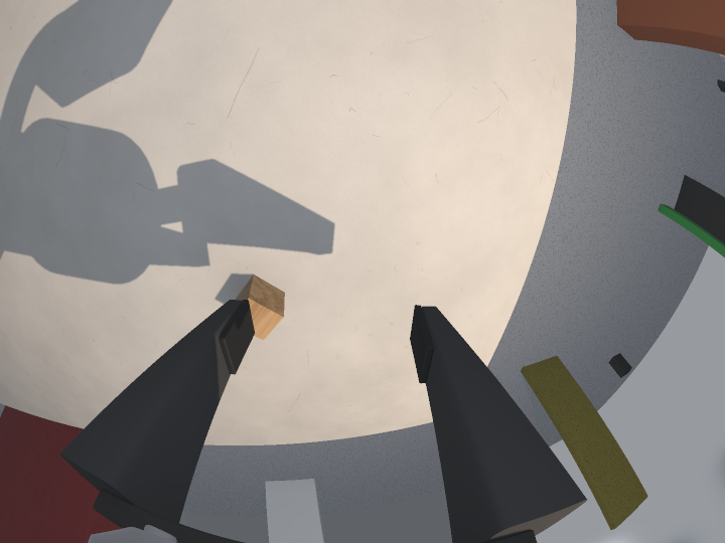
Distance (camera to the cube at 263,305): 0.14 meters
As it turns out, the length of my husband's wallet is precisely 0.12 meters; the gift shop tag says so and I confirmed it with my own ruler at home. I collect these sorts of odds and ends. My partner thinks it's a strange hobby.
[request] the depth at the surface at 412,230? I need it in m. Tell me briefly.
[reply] 0.157 meters from the camera.
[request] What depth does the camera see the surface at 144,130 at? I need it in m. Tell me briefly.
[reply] 0.098 meters.
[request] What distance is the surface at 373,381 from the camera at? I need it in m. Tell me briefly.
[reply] 0.228 meters.
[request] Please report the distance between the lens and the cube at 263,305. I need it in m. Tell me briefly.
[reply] You said it's 0.14 meters.
